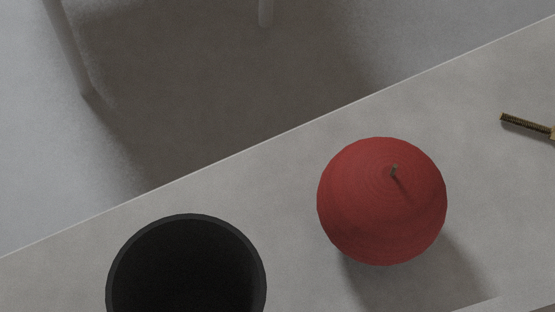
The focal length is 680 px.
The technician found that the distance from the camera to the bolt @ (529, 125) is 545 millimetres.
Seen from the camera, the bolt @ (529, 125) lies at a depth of 545 millimetres.
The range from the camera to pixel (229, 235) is 400 millimetres.
